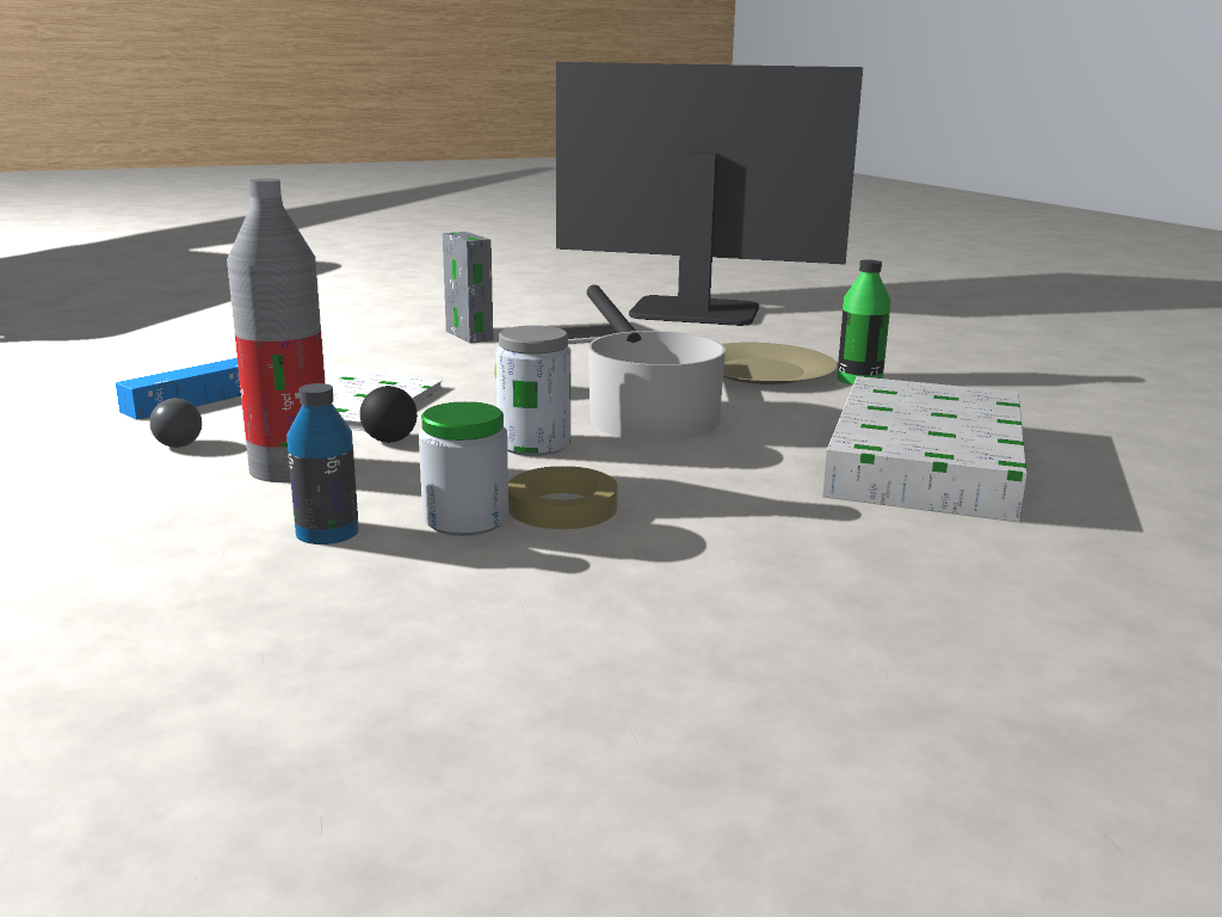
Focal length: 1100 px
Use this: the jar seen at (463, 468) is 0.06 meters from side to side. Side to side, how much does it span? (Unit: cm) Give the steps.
Actual span ≈ 6.0 cm (from the question)
There's nothing to calculate: the width is 6.0 cm.
